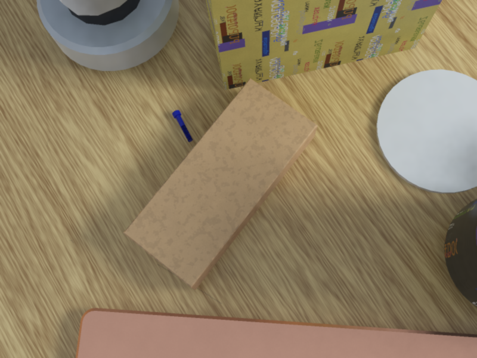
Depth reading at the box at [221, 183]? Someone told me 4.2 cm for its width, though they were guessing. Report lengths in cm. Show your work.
Actual size ≈ 6.2 cm
Opposite edges: (188, 153), (258, 209)
Size in the image = √((258 - 188)² + (209 - 153)²) = 90 px
Focal length ≈ 560 px
Depth = focal length · actual size / size in the image = 560 · 6.2 / 90 = 38.6 cm
